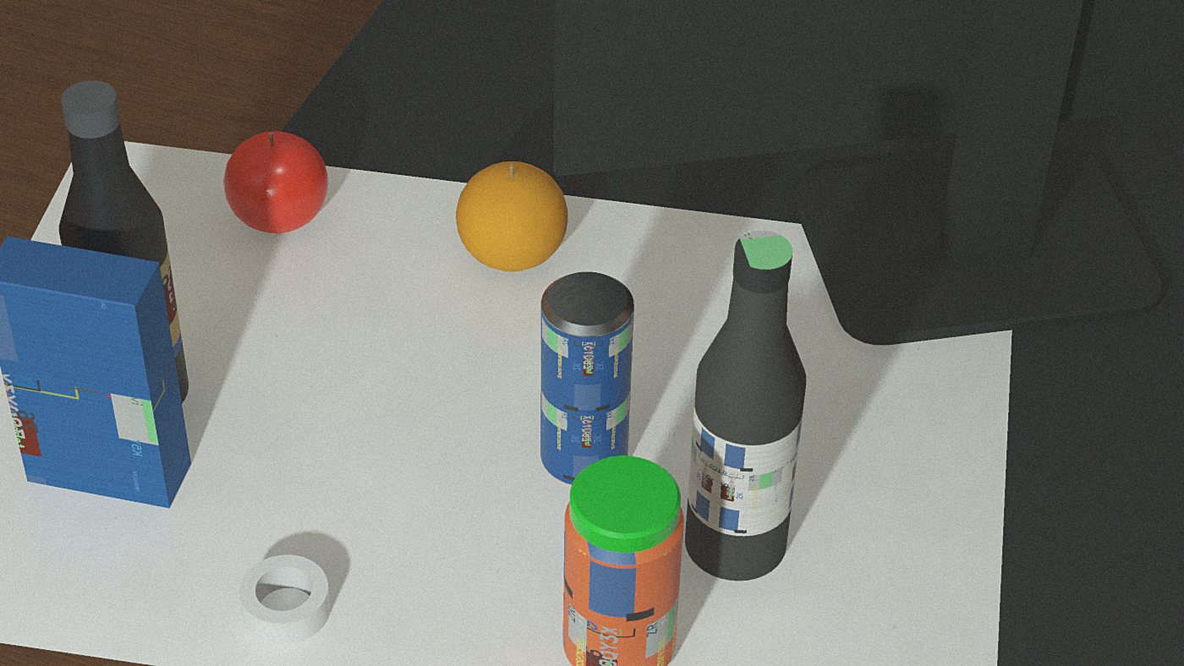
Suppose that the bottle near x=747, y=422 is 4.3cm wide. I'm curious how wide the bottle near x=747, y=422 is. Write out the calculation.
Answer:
Physical span = 4.3 cm (as stated)
No estimate is needed, so the answer is 4.3 cm.
